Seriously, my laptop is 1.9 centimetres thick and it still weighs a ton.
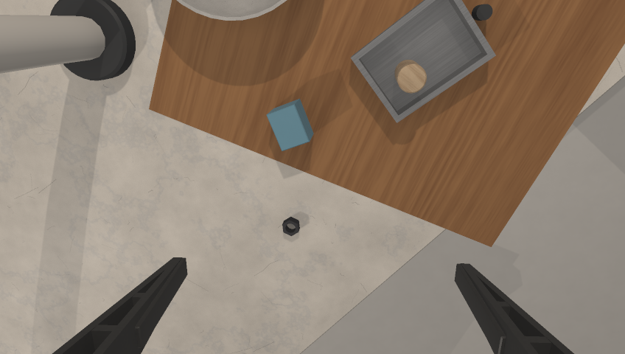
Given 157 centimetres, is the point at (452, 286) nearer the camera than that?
Yep
